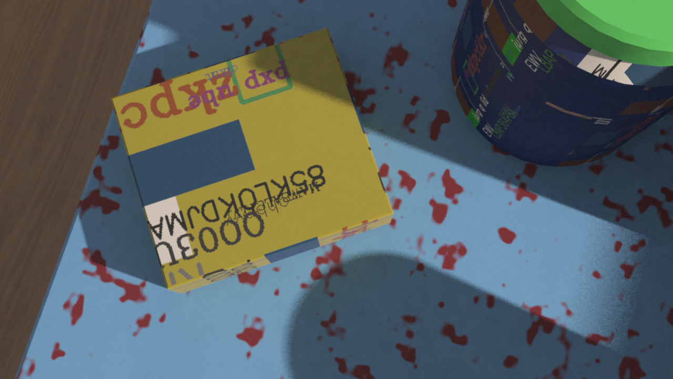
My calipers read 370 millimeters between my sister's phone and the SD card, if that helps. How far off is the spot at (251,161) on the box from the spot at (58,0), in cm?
80.2 cm
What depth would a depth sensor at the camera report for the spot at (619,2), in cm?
21 cm
